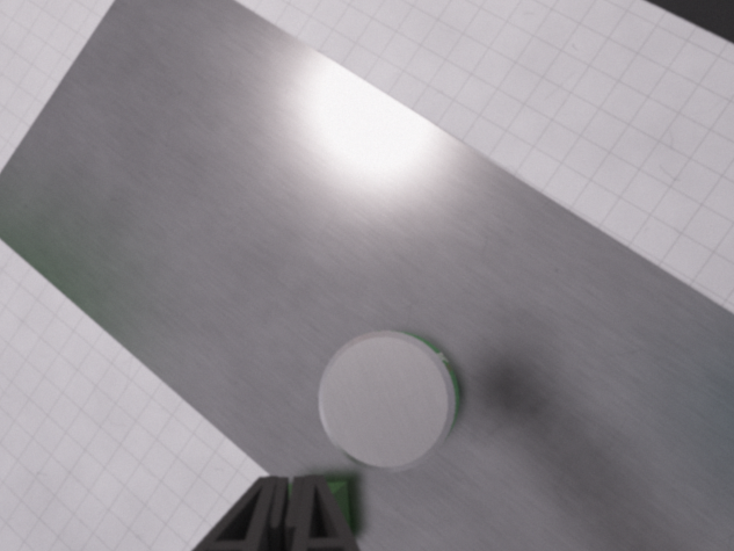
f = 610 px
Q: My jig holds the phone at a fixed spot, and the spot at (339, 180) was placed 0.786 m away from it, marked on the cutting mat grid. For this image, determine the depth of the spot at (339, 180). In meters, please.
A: 0.786 m
